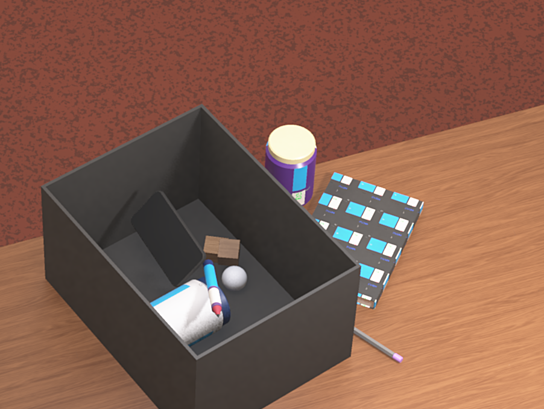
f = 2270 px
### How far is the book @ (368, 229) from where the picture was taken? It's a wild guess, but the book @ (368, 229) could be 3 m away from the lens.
3.65 m.

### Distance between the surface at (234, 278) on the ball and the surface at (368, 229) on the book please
0.25 m.

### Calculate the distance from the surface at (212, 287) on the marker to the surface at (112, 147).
1.22 m.

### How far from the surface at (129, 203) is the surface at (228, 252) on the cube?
0.18 m.

